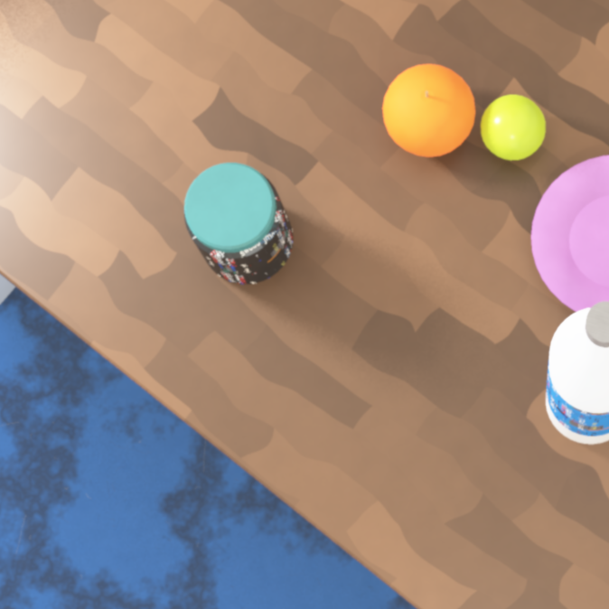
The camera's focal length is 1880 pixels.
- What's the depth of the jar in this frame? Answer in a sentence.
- Seen from the camera, the jar lies at a depth of 1.54 m.
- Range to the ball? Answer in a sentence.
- The scene depth at the ball is 1.62 m.
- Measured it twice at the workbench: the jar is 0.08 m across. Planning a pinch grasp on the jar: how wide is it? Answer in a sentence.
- Edge to edge, the jar spans 0.08 m.
